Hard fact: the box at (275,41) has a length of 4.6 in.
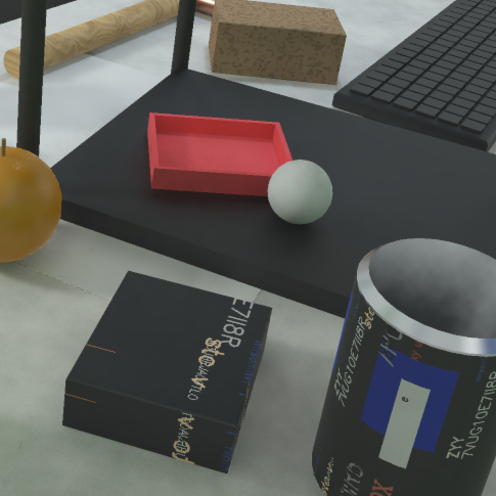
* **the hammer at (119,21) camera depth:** 33.4 in
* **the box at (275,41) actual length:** 4.6 in
